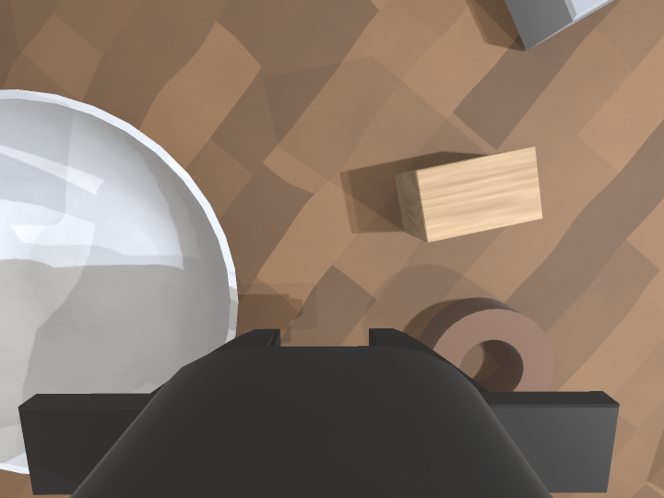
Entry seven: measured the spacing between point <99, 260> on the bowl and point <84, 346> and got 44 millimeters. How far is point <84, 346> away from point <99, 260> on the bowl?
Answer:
44 millimeters
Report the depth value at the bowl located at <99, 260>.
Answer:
approximately 176 millimeters
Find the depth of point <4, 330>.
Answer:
approximately 173 millimeters
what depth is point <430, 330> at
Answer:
approximately 187 millimeters
